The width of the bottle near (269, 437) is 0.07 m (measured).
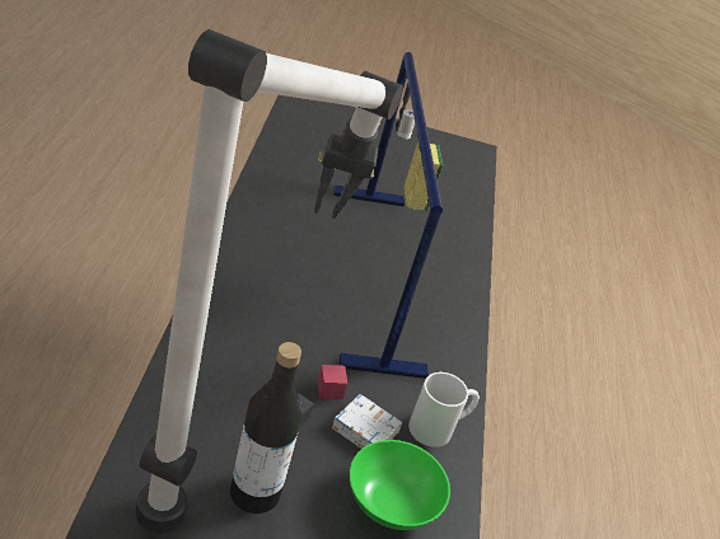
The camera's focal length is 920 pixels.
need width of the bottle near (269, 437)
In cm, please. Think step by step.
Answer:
Real span = 7.0 cm, as given
So the width is 7.0 cm.
